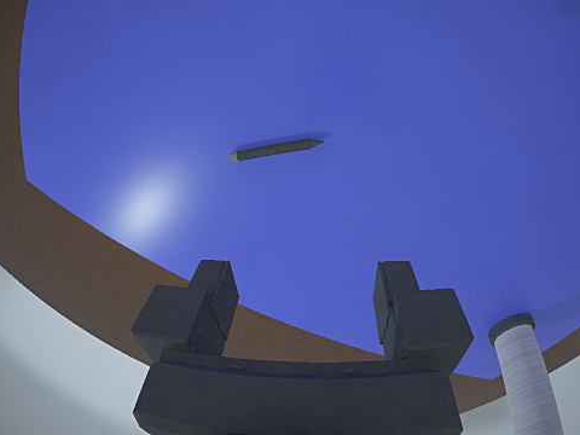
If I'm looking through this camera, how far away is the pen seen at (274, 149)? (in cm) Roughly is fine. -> about 25 cm
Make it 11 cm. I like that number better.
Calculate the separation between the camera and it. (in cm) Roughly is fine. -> about 25 cm
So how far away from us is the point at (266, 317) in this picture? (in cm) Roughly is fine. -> about 201 cm
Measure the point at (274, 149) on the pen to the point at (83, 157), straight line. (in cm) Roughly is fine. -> about 26 cm
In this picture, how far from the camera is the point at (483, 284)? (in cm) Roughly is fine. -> about 32 cm
